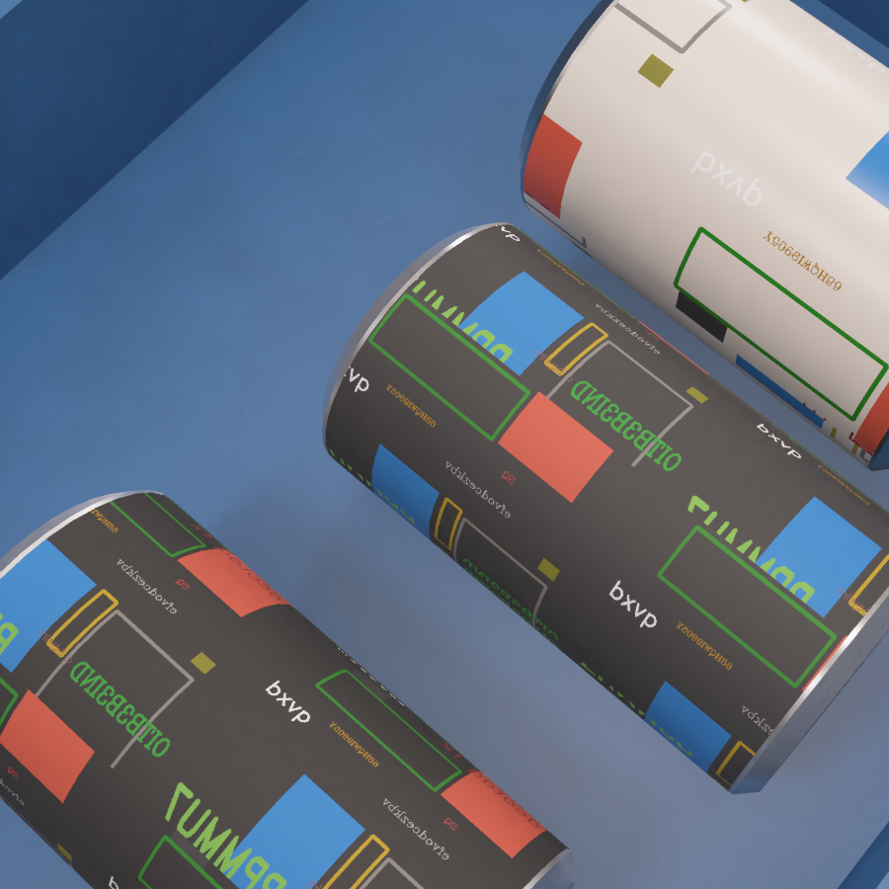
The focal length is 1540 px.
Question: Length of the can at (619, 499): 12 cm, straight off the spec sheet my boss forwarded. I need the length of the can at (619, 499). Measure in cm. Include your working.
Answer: Real size ≈ 12.0 cm (given)
No estimate is needed, so the answer is 12.0 cm.
